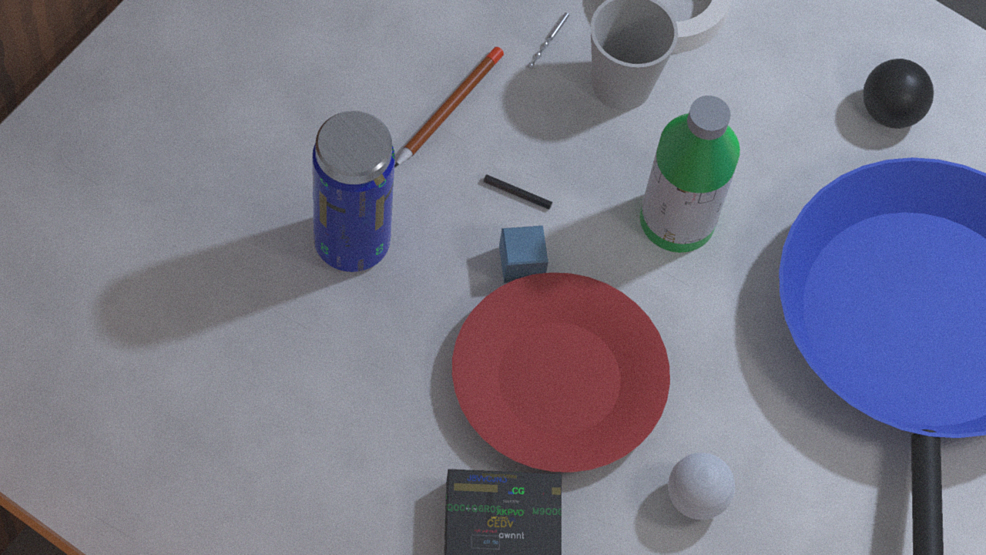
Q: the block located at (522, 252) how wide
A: around 0.04 m
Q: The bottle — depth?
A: around 1.54 m
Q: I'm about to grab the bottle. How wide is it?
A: around 0.06 m
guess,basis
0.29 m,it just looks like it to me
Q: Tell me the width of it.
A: around 0.06 m
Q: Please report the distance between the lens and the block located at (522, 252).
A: around 1.6 m
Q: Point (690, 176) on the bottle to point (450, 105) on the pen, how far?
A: around 0.24 m
